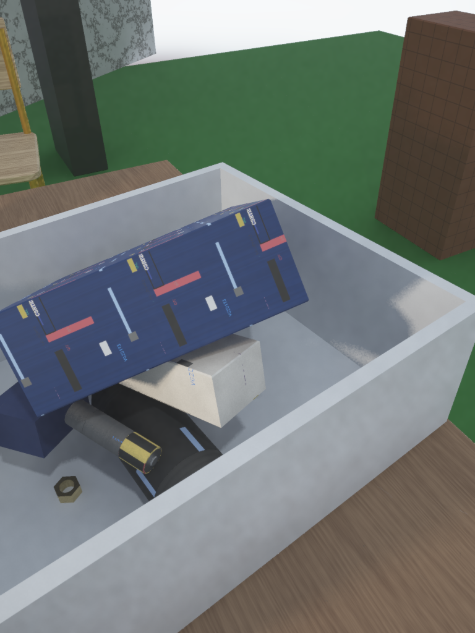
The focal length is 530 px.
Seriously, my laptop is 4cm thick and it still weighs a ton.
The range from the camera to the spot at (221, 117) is 350.9cm.
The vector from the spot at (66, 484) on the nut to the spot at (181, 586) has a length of 13.6cm.
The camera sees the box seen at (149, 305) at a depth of 29.5cm.
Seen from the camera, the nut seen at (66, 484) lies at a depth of 37.6cm.
